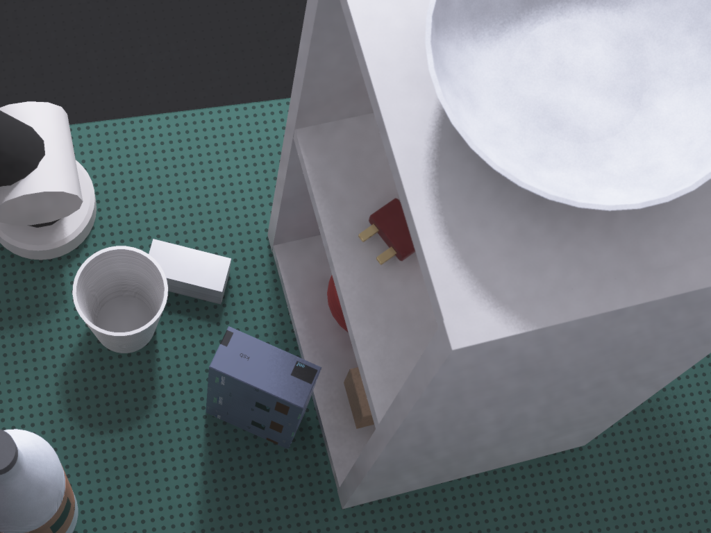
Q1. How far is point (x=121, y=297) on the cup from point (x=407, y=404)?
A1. They're about 498 millimeters apart.

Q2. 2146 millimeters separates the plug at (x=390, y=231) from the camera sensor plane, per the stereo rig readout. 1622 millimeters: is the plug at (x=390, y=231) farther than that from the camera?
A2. yes

